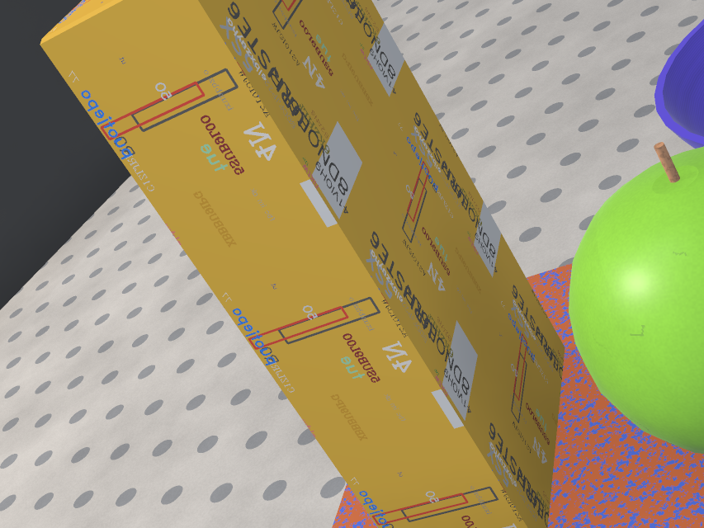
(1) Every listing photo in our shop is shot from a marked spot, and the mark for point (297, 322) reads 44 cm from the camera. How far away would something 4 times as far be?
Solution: Going by the figure you gave, it's 176 cm.
